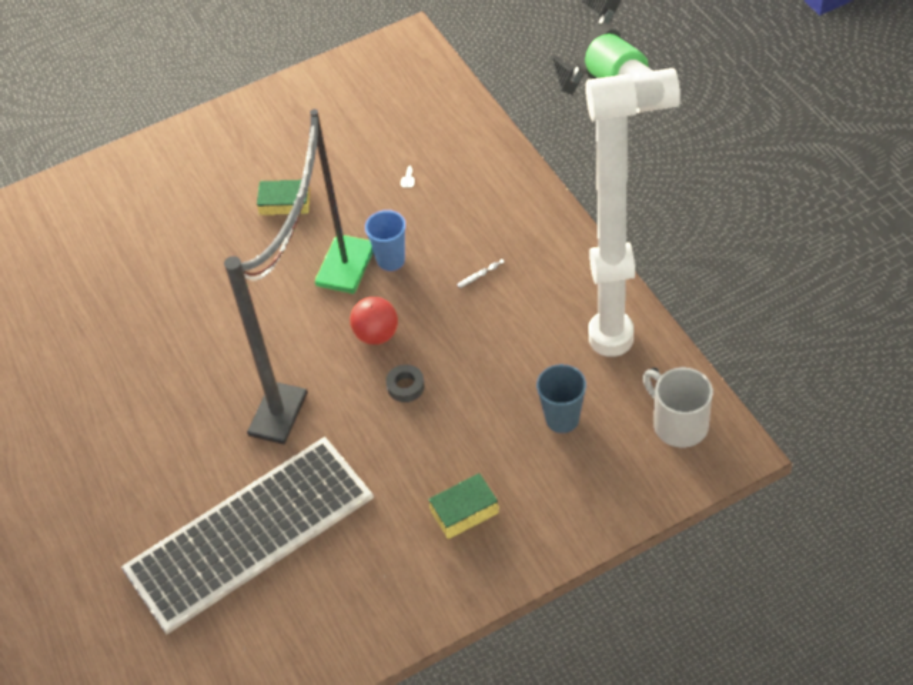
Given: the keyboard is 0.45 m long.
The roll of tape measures 0.07 m across.
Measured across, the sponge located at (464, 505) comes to 0.11 m.
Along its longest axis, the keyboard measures 0.45 m.
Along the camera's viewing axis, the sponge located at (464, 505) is 2.79 m out.
